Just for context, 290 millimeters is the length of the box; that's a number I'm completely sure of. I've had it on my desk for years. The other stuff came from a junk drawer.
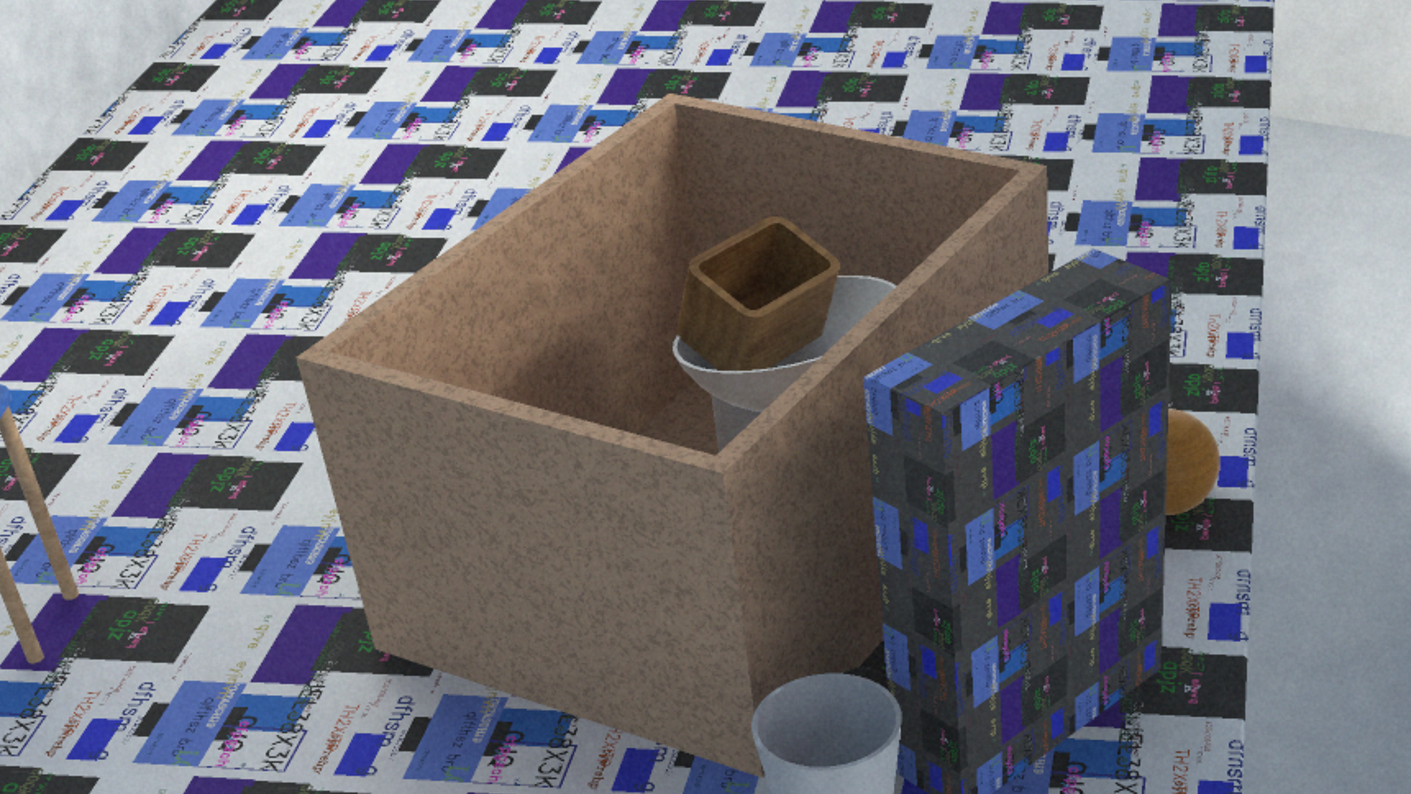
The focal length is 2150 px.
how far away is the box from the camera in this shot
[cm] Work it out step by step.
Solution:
Physical span = 29.0 cm (given)
Endpoints: (1017, 292), (1017, 775)
Span in pixels = 775 - 292 = 483 px
Depth = focal length * physical span / span in pixels = 2150 * 29.0 / 483 = 129.1 cm
